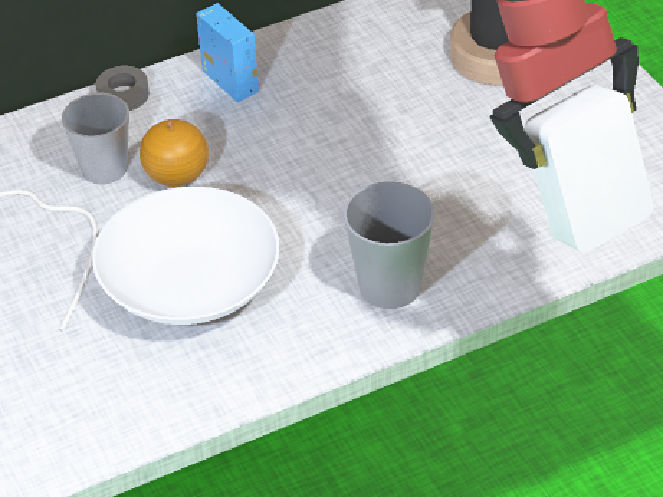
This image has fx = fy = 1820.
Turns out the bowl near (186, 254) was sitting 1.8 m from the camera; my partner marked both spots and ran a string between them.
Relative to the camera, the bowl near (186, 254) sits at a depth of 1.8 m.
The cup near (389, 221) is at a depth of 1.75 m.
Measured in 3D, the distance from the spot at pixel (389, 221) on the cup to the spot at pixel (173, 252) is 0.22 m.
